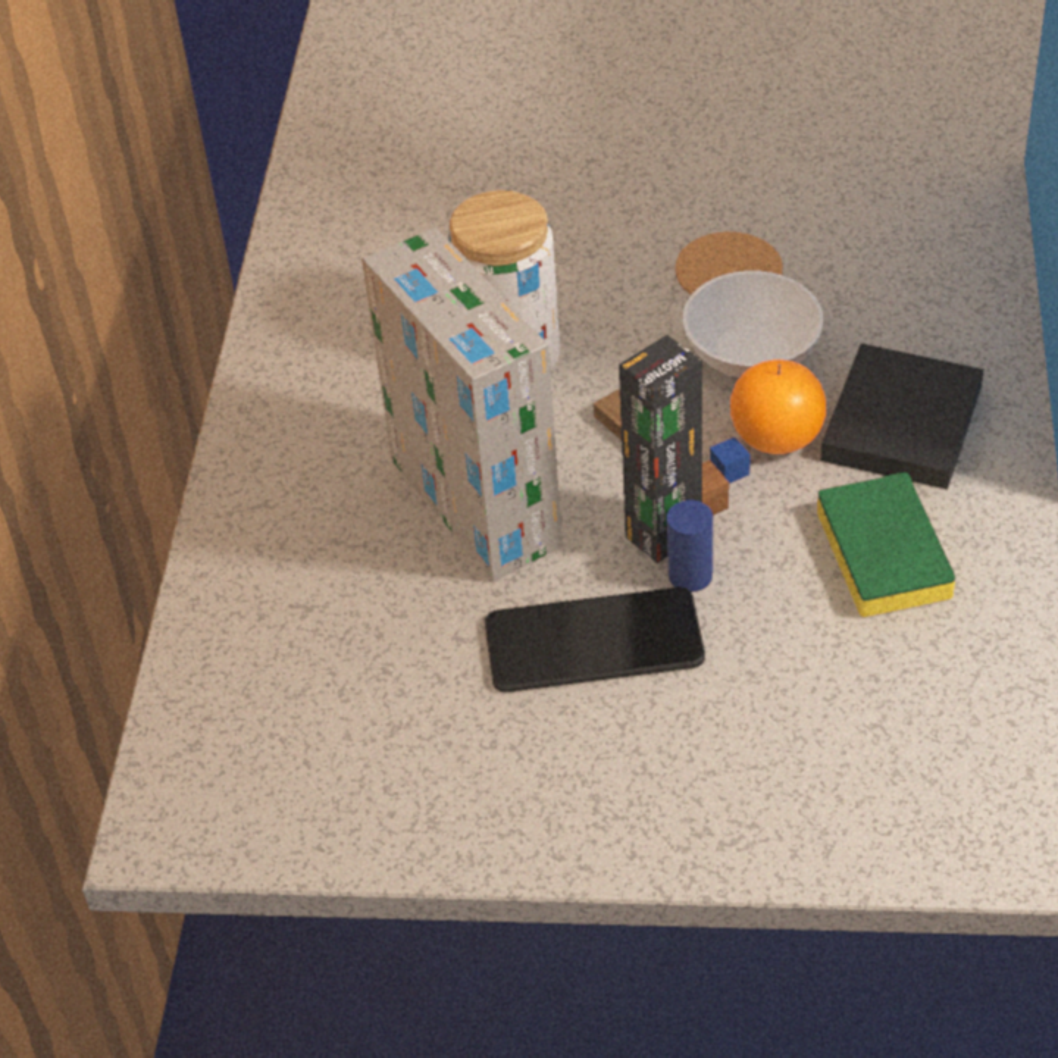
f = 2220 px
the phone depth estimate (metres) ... 1.63
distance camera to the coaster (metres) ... 1.92
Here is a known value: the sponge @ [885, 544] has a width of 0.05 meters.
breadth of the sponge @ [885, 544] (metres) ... 0.05
